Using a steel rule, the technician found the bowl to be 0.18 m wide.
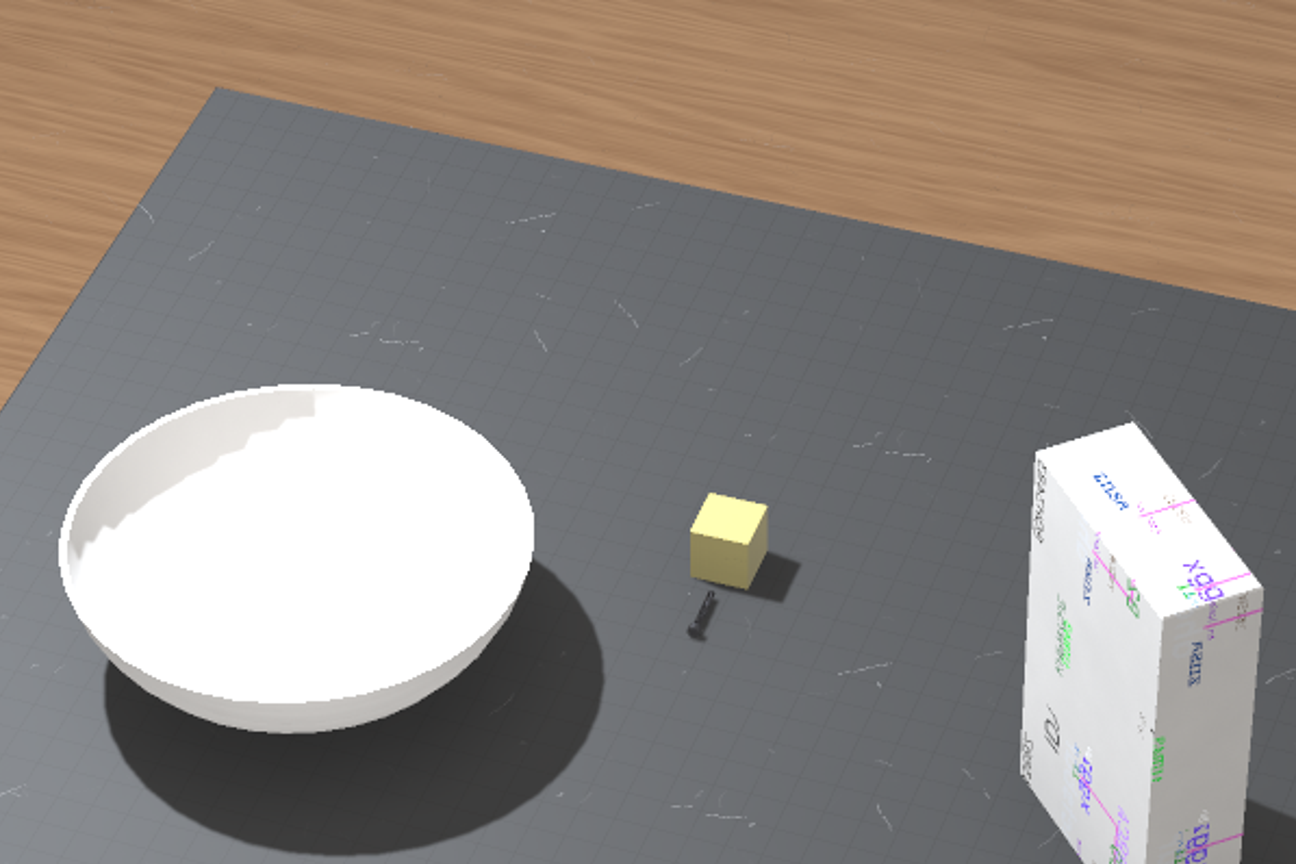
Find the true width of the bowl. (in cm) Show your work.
Real size = 18.0 cm (given)
Answer: 18.0 cm
